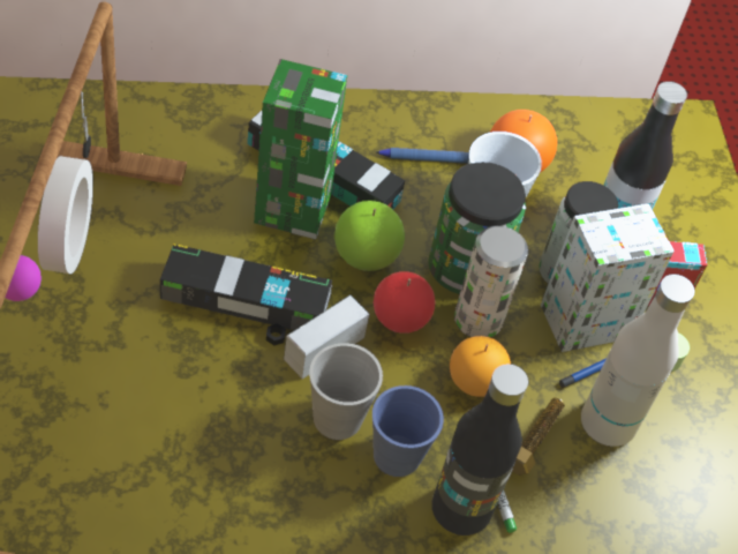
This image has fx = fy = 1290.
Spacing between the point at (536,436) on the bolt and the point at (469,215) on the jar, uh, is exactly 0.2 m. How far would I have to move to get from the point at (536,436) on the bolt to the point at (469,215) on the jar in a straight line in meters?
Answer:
0.2 m.
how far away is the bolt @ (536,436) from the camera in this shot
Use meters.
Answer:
1.1 m.
